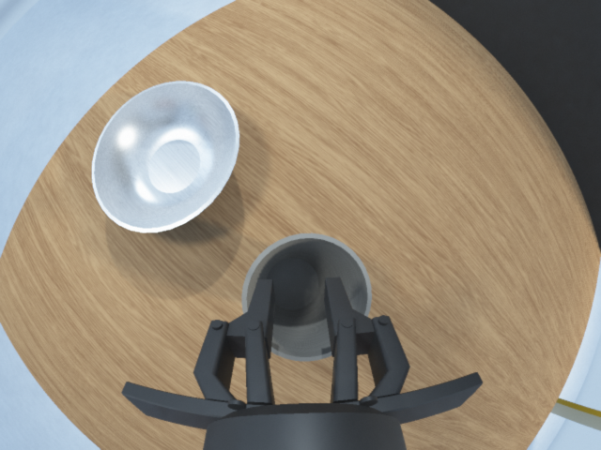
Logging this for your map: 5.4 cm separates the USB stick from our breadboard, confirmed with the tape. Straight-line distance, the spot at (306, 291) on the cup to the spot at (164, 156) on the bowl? 20.5 cm
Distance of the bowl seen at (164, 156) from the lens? 22.9 cm
